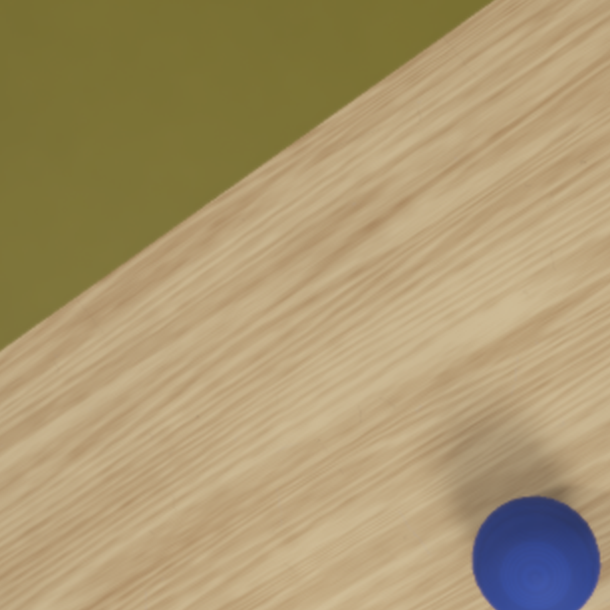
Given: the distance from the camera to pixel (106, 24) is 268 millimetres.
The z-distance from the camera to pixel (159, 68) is 264 millimetres.
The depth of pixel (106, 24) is 268 millimetres.
